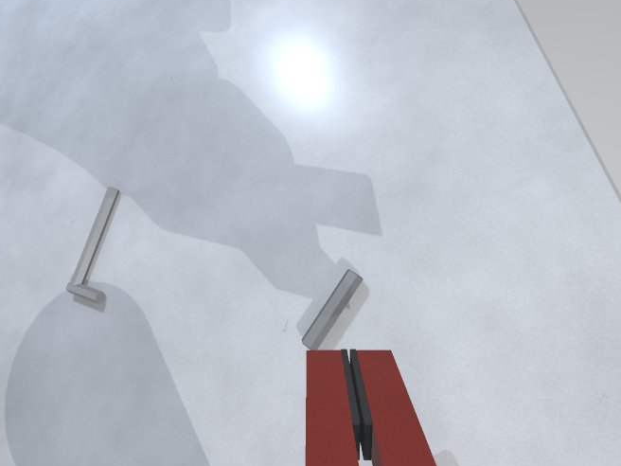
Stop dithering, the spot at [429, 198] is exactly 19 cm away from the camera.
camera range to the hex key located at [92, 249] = 25.4 cm
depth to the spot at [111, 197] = 26 cm
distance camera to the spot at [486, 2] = 20.7 cm
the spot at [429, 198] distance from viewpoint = 19 cm
